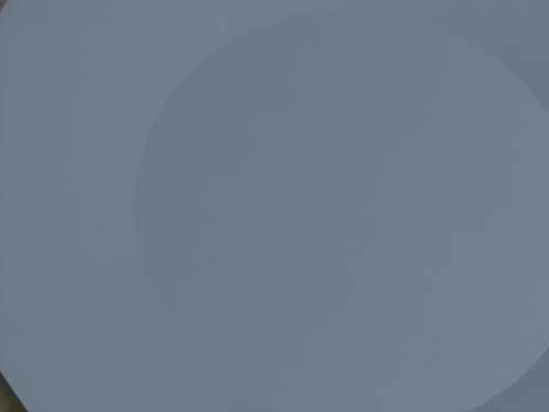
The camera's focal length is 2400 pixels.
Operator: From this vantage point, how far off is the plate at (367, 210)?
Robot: 465 mm.
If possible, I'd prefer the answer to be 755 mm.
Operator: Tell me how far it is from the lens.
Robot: 465 mm.
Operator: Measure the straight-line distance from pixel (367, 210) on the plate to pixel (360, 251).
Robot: 9 mm.
